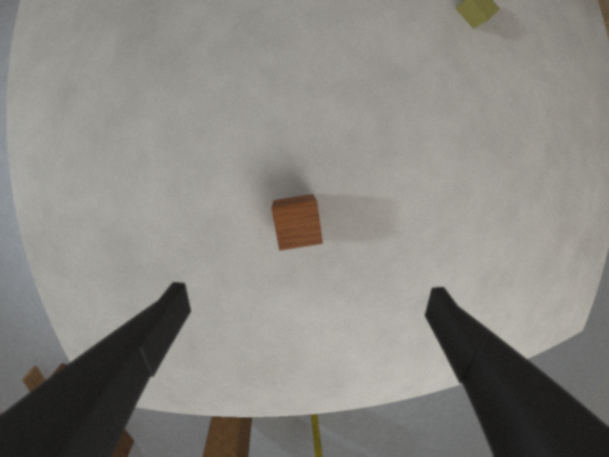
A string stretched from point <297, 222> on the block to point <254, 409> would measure 10.2 inches.
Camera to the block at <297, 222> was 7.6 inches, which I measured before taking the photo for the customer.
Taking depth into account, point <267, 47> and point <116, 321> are 11.8 inches apart.
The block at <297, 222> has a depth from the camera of 7.6 inches.
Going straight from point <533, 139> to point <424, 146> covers 5.5 inches.
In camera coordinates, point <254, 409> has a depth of 11.2 inches.
